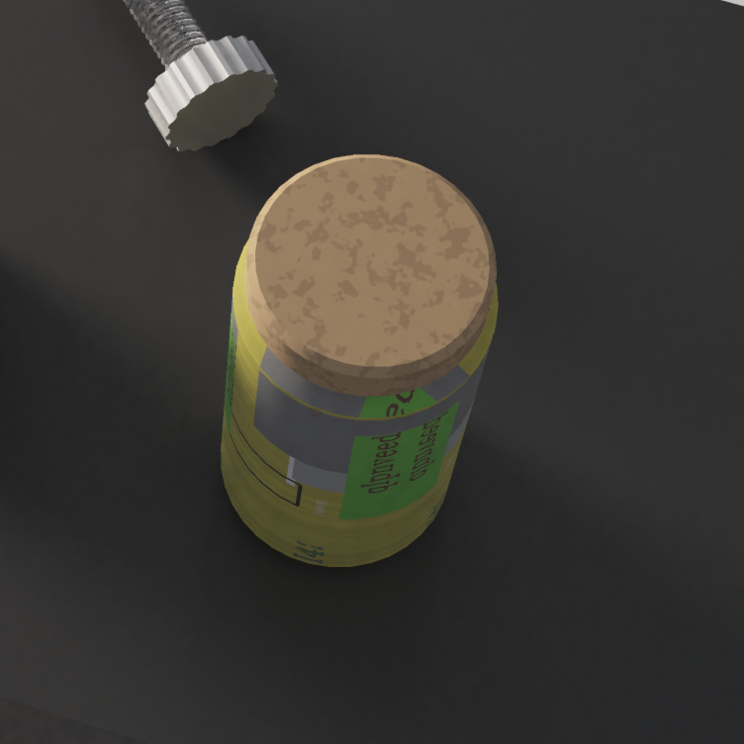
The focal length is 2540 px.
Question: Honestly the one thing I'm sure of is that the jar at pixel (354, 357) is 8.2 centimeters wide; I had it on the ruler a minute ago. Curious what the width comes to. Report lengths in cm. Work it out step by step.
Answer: Actual size = 8.2 cm (your figure)
No estimate is needed, so the answer is 8.2 cm.
